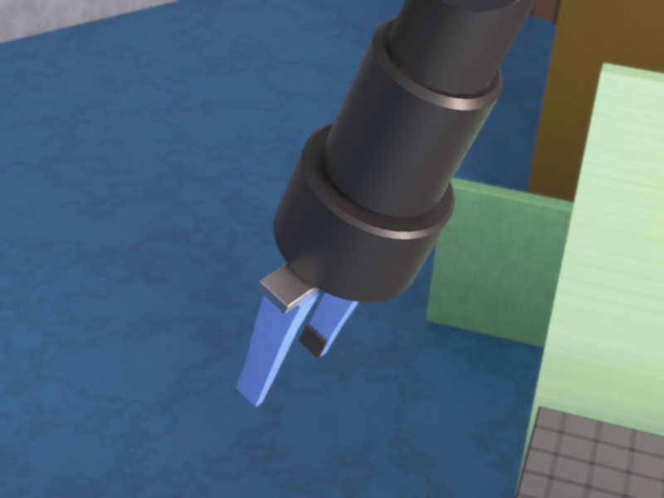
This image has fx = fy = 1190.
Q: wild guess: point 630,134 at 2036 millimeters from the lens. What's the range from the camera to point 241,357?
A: 2123 millimeters
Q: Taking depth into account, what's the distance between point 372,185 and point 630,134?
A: 599 millimeters
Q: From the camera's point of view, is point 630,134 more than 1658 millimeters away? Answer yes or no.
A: no
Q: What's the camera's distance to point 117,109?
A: 2954 millimeters
